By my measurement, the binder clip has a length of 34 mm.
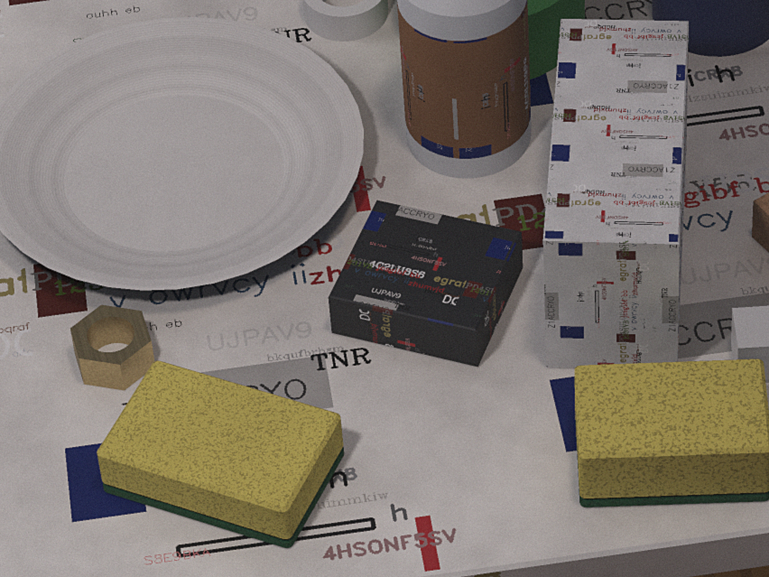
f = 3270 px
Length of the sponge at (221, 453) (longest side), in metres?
0.11 m
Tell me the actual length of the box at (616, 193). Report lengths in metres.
0.18 m
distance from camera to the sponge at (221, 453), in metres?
1.62 m
